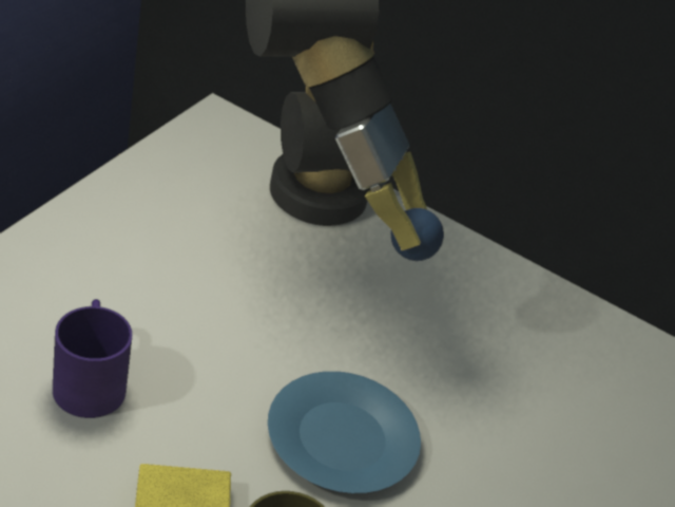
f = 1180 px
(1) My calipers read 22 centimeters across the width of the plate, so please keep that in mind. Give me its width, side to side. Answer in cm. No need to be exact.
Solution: 22
